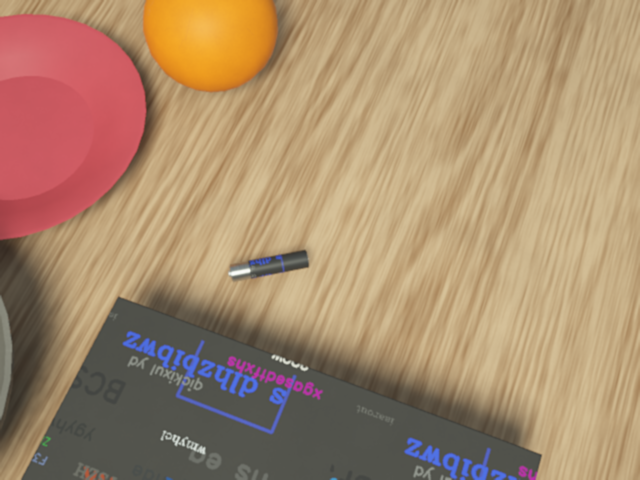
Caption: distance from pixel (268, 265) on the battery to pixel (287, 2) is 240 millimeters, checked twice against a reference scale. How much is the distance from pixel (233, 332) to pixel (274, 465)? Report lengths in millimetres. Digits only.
116
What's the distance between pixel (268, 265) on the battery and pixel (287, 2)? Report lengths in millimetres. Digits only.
240
